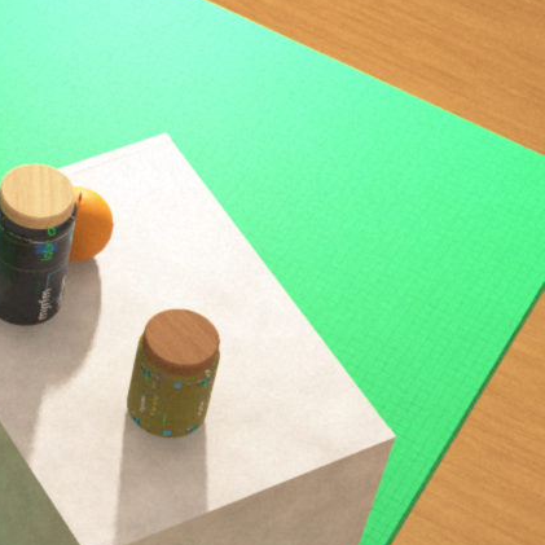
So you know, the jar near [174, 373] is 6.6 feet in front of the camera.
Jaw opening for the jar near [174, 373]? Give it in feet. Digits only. 0.2
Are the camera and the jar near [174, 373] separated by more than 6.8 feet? No.
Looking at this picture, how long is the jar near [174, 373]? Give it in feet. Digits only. 0.4
